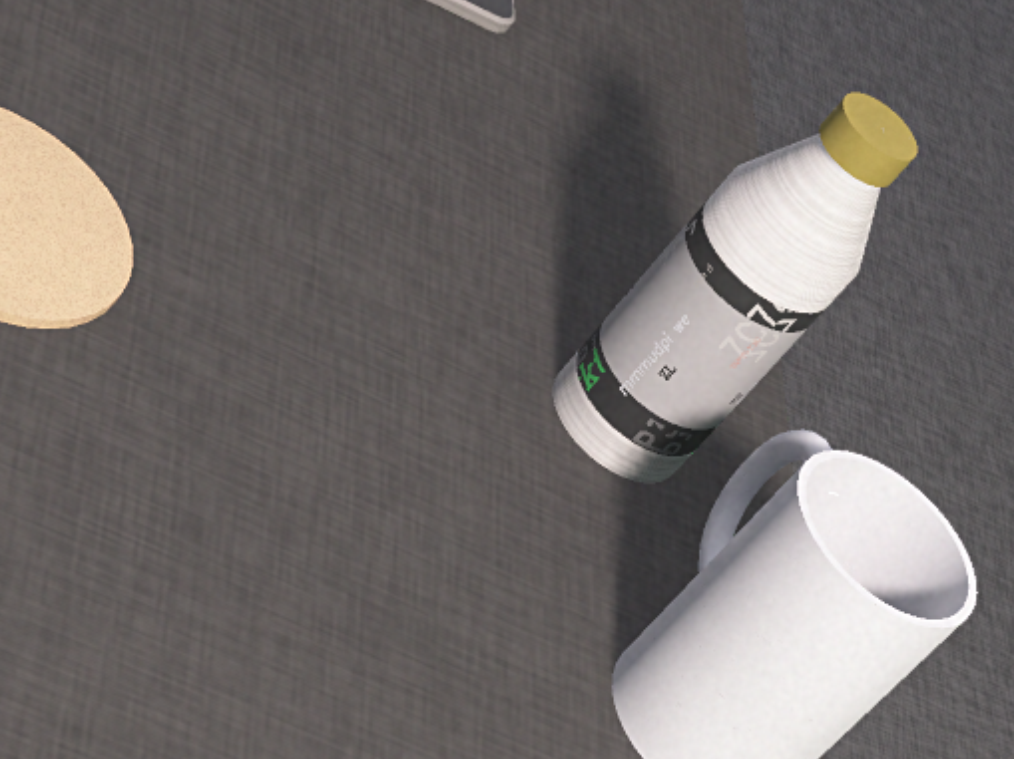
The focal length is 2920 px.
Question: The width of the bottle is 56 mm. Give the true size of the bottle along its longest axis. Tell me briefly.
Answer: 170 mm.

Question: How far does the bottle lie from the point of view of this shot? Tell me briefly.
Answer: 1028 mm from the camera.

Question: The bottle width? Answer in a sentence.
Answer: That's given as 56 mm.

